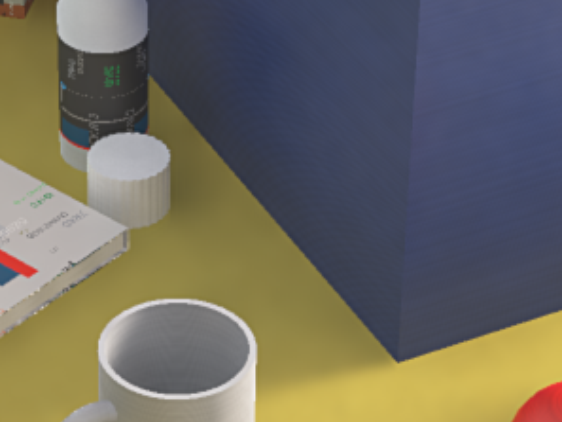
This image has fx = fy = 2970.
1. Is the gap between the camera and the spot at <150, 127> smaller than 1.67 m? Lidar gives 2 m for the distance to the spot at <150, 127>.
No.
